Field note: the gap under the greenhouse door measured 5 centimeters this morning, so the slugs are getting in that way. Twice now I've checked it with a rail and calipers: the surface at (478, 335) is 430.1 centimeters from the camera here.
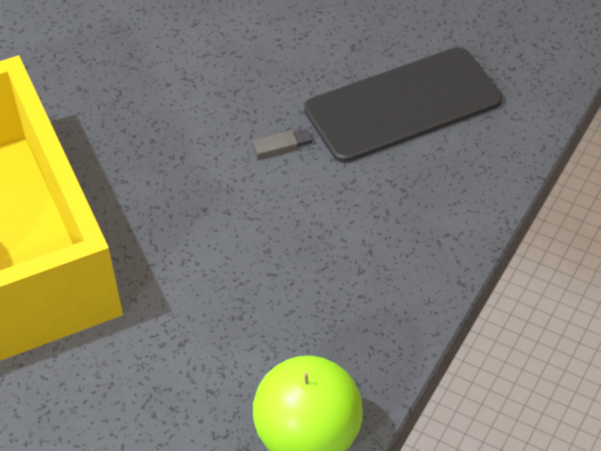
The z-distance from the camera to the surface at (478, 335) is 430.1 centimeters.
